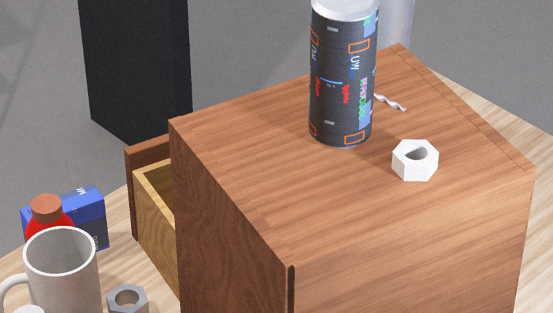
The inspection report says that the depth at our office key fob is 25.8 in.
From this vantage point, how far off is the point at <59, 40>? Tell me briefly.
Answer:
132.2 in from the camera.
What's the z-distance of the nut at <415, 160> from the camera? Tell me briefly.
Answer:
Approximately 42.6 in.
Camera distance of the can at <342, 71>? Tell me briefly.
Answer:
It's about 40.9 in away.
